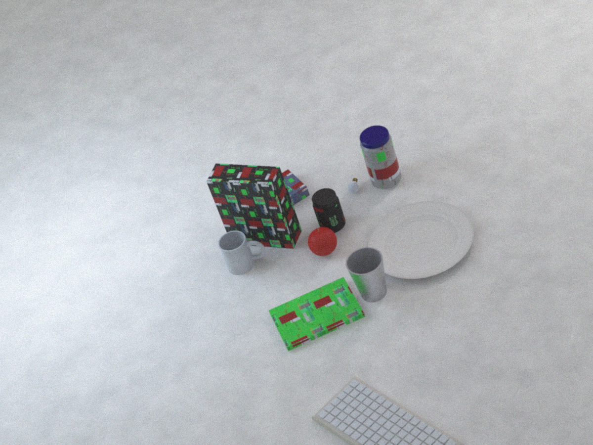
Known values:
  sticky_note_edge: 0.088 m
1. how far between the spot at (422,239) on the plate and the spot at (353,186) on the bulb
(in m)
0.25 m
